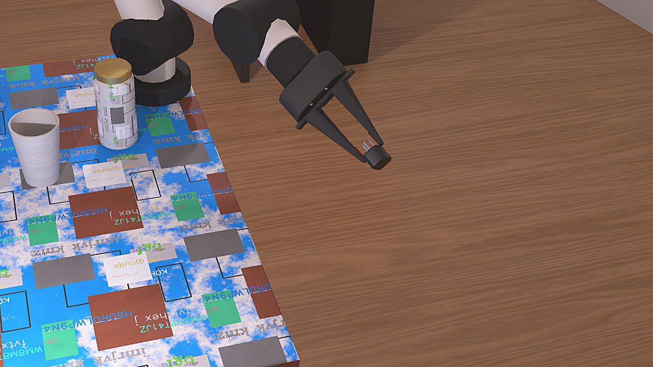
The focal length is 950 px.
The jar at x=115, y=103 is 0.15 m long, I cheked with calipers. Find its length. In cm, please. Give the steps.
Actual size ~ 15.0 cm (given)
So the length is 15.0 cm.
